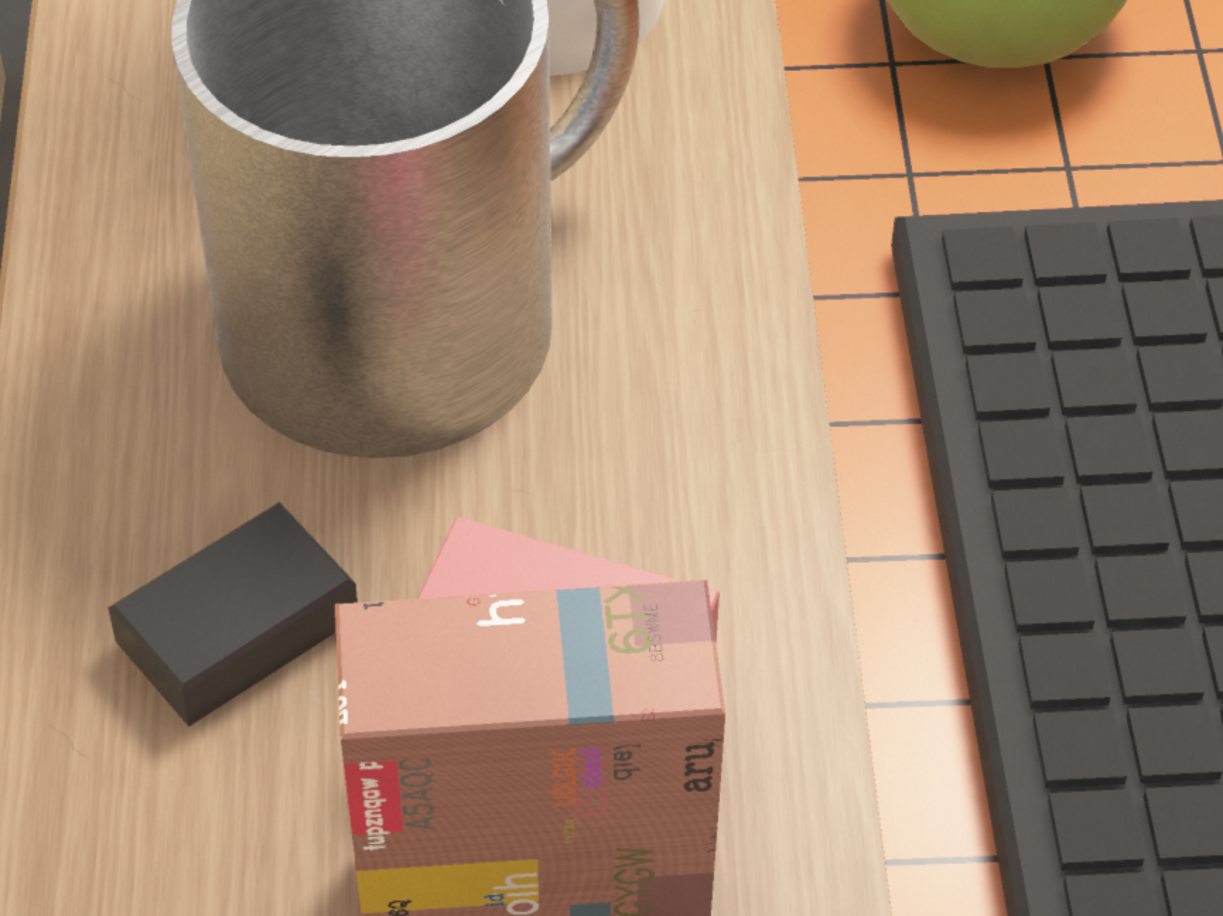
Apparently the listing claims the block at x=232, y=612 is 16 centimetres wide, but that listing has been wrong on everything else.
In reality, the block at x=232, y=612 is 3 centimetres wide.
